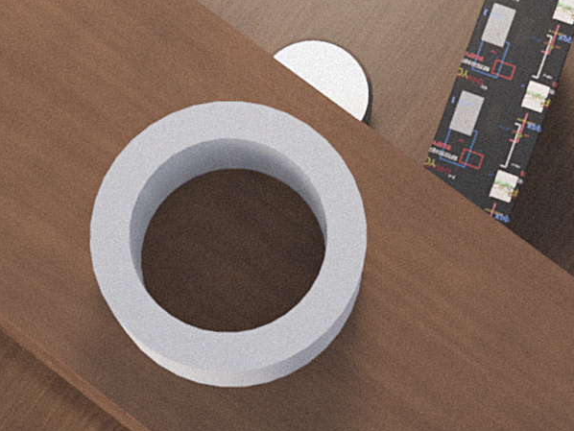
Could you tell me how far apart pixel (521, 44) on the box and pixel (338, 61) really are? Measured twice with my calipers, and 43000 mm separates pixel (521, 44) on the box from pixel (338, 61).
It looks closer to 280 mm, so I'd double-check that 43000 mm.
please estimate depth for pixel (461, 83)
Estimated at 935 mm.
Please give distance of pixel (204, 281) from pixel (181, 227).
My estimate is 24 mm.
